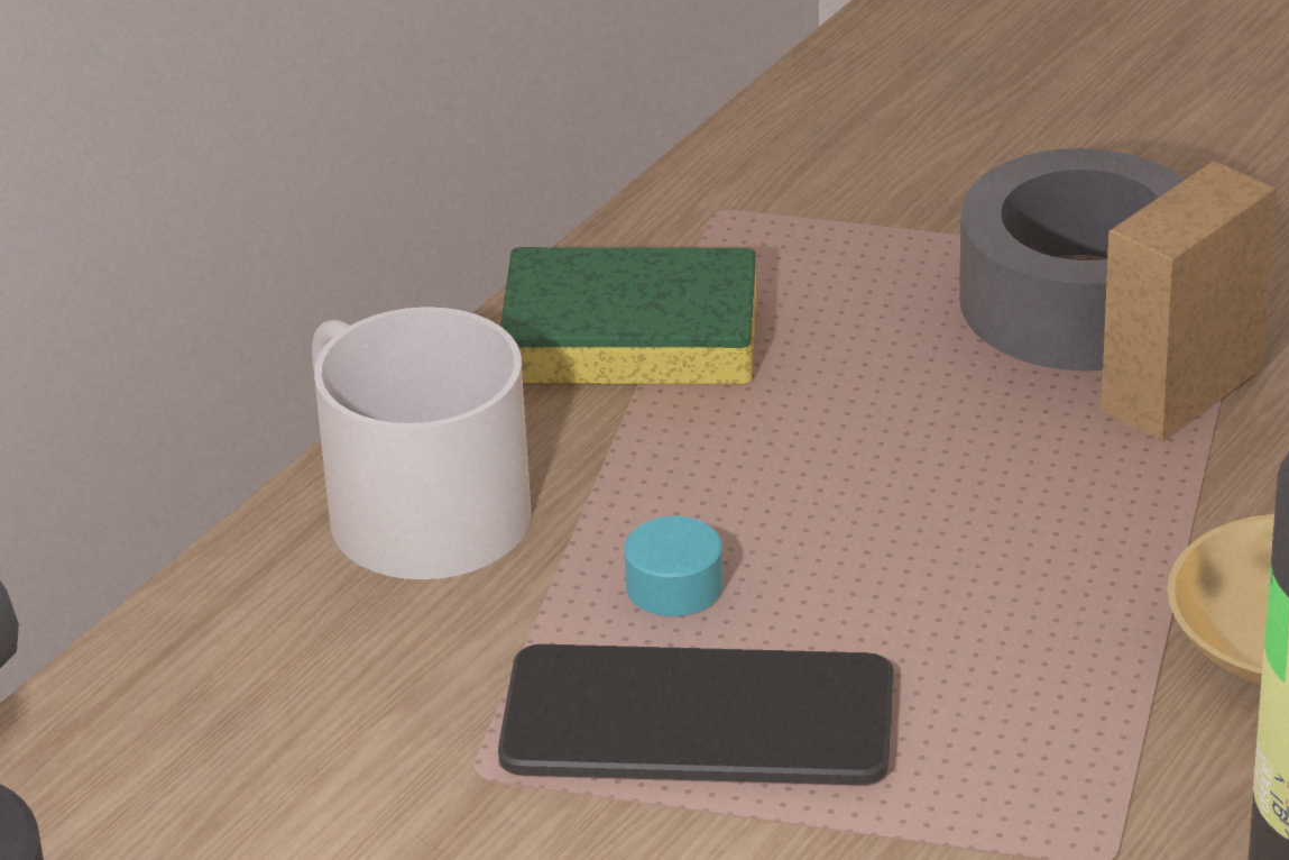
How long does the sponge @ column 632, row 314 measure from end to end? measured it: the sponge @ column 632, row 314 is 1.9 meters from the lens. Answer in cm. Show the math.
Depth = 190.0 cm (your figure)
Endpoints: (502, 315), (754, 315)
Size in pixels = 754 - 502 = 252 px
Focal length ≈ 3880 px
Real size = depth * size in pixels / focal length = 190.0 * 252 / 3880 = 12.3 cm
